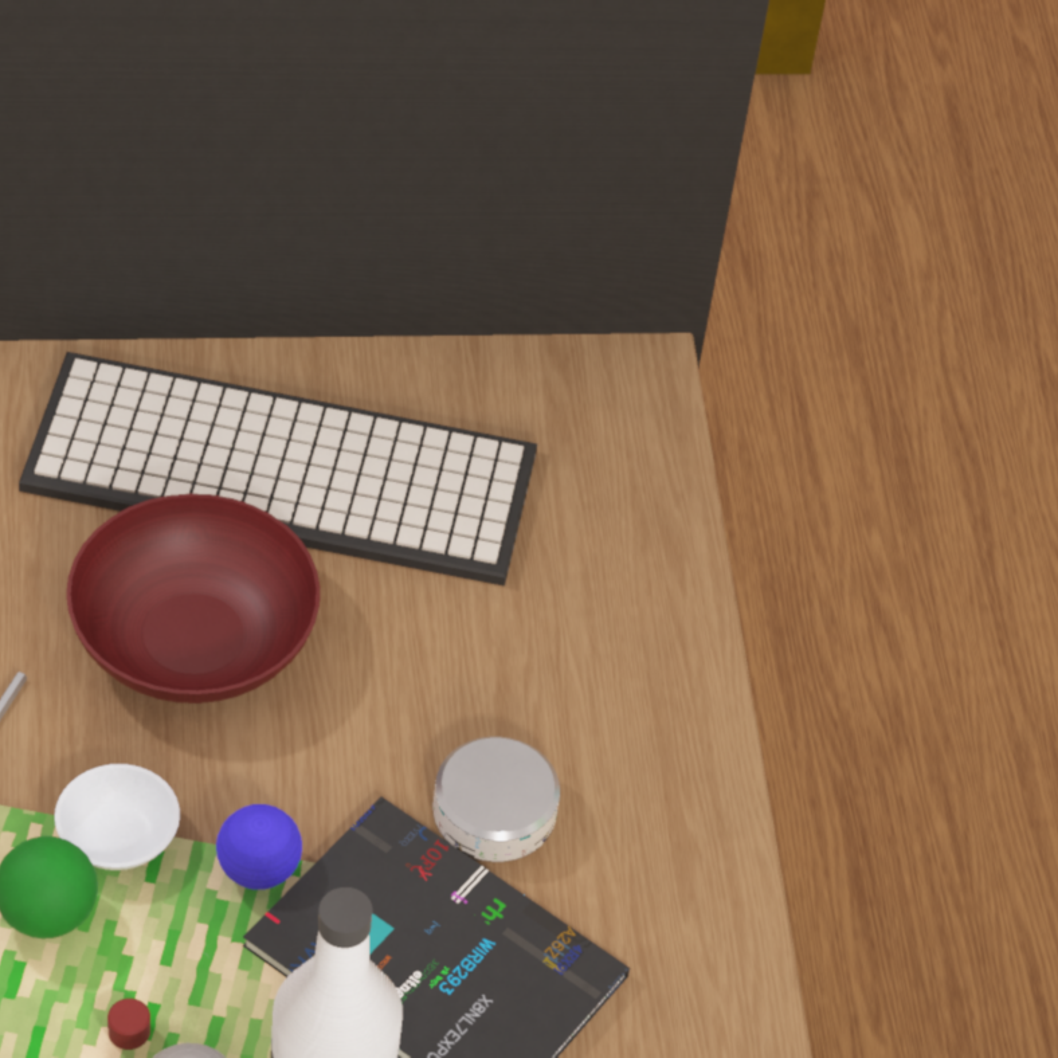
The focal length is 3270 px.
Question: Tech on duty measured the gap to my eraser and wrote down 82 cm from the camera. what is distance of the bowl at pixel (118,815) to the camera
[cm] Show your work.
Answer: True size ~ 7.6 cm
Endpoints: (77, 779), (162, 851)
Size in the image = sqrt((162 - 77)**2 + (851 - 779)**2) = 111 px
Distance = focal length * true size / size in the image = 3270 * 7.6 / 111 = 223.9 cm
